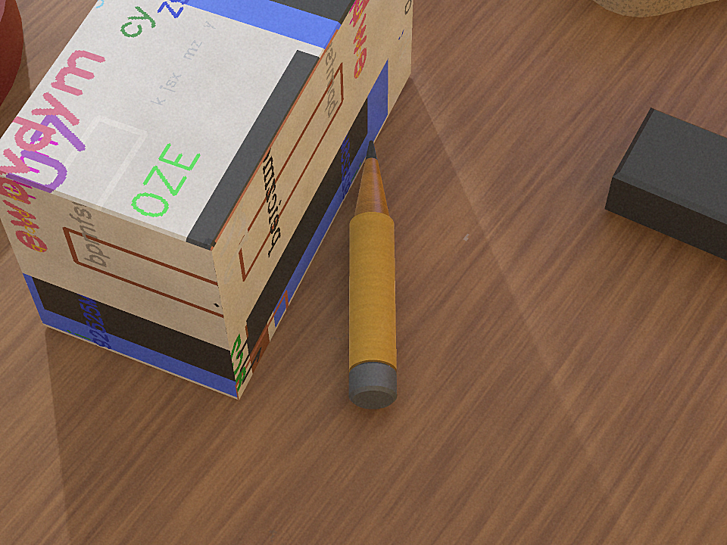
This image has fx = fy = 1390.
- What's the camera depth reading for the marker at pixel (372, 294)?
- ~15.3 inches.
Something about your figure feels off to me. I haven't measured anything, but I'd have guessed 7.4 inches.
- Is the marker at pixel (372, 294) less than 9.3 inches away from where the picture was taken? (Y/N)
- N.
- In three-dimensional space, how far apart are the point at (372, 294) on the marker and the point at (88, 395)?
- ~3.3 inches.
